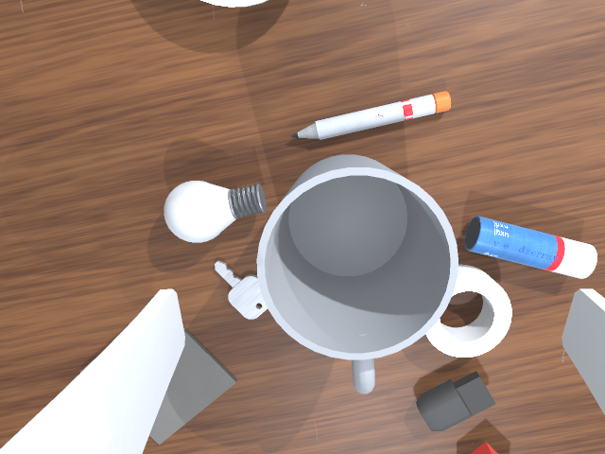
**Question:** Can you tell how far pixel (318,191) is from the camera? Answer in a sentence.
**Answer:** Pixel (318,191) is at a depth of 9.8 inches.

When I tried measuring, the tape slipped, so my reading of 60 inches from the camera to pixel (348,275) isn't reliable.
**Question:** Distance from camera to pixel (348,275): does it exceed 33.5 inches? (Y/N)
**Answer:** N

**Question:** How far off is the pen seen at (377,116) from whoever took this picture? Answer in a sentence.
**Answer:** Measured from the camera, the pen seen at (377,116) is 9.1 inches away.

